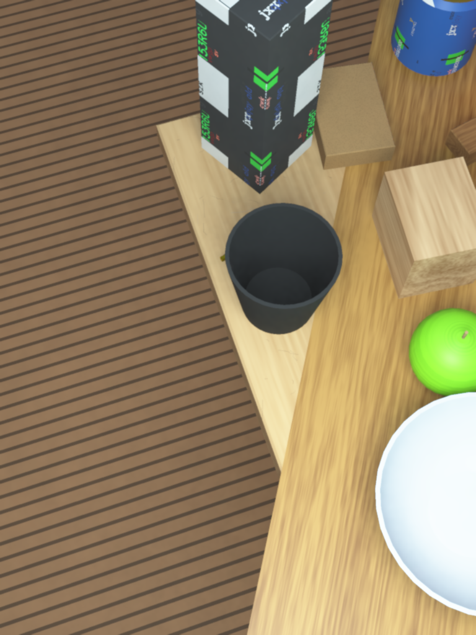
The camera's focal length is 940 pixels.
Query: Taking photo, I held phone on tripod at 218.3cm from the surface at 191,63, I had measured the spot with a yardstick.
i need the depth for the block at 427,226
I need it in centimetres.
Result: 87.8cm
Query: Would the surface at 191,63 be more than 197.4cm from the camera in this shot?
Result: yes
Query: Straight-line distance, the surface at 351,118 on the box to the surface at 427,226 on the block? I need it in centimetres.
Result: 17.9cm
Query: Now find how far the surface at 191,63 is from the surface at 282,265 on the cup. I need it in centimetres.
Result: 135.7cm
